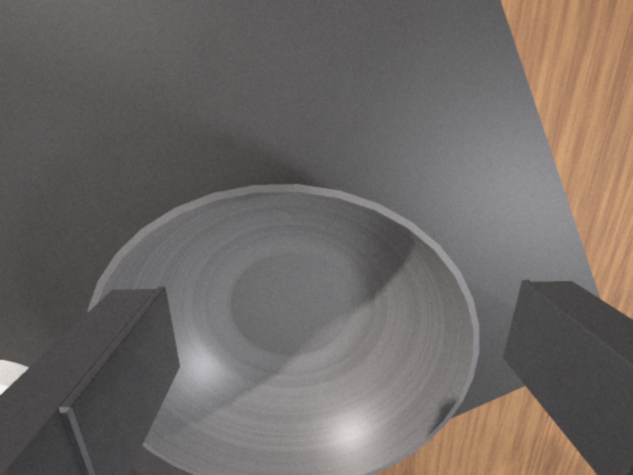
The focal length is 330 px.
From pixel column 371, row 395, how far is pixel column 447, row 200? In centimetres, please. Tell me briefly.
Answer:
That's roughly 13.5 cm.
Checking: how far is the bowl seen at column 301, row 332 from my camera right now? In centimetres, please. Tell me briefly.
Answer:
It's roughly 22.6 cm from the lens.
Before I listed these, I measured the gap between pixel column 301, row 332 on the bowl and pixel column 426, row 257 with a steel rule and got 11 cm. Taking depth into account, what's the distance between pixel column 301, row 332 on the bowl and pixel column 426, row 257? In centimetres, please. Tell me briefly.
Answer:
According to the information above, 11 cm.
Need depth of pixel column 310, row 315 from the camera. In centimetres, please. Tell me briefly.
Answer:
It's 22.9 cm away.
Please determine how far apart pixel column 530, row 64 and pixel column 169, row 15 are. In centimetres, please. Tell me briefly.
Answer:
18.6 cm
